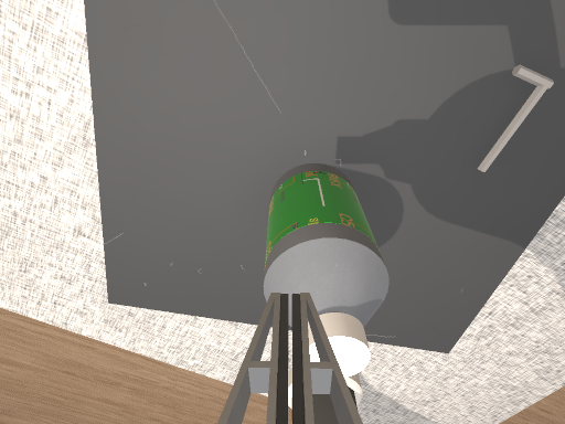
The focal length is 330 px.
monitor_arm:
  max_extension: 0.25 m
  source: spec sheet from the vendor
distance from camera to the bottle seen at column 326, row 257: 0.16 m
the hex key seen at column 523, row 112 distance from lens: 0.23 m
